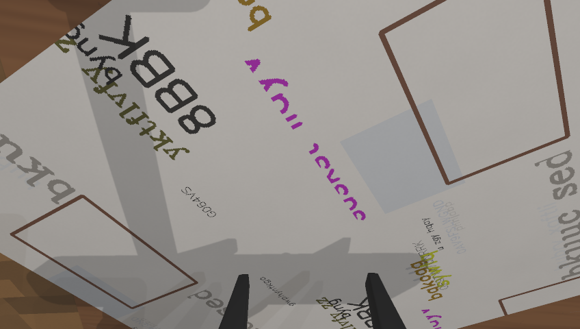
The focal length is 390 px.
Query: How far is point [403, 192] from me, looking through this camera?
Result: 5.5 in.
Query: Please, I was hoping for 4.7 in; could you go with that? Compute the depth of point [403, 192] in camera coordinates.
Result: It's 5.5 in away.
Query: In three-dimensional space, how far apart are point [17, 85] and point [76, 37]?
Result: Estimated: 1 in.
